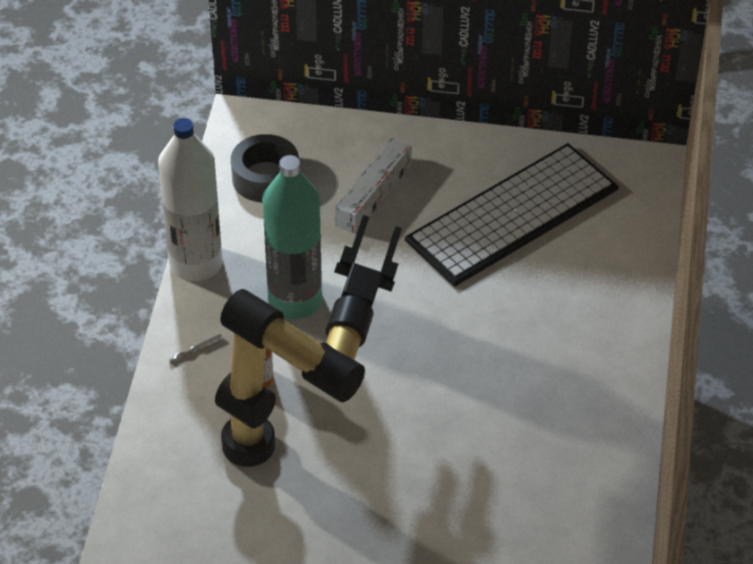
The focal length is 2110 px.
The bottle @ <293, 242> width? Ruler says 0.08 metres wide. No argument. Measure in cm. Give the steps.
True span ≈ 8.0 cm, as given
There's nothing to calculate: the width is 8.0 cm.
